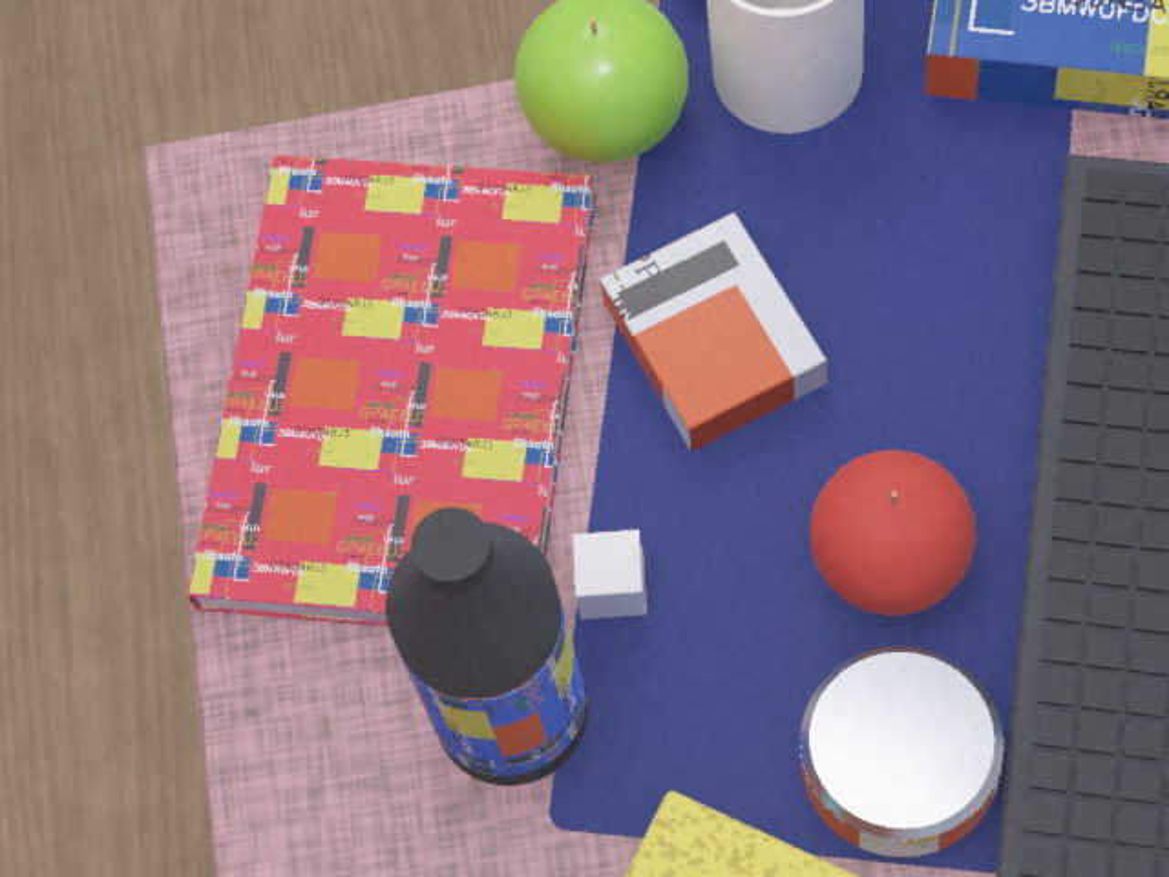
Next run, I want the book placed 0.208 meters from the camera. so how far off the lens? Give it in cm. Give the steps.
Real size ~ 15.8 cm
Endpoints: (232, 370), (565, 416)
Size in pixels = sqrt((565 - 232)**2 + (416 - 370)**2) = 336 px
Focal length ~ 2610 px
Distance = focal length * real size / size in pixels = 2610 * 15.8 / 336 = 122.7 cm
